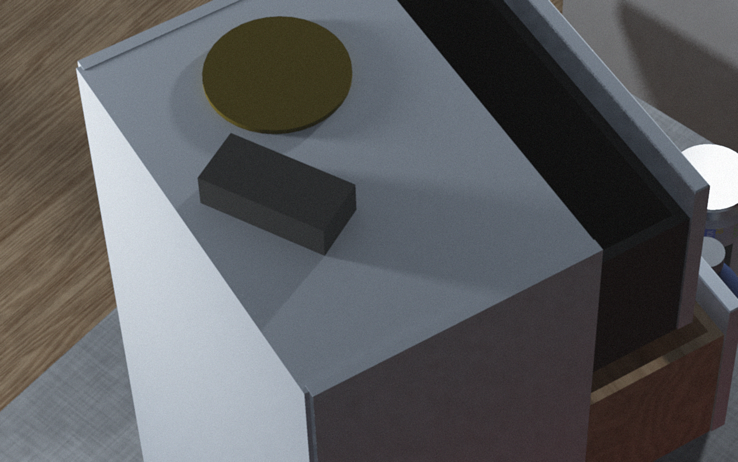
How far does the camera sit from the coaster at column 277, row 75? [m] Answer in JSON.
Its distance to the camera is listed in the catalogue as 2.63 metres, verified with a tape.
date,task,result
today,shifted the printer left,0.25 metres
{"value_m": 2.63}
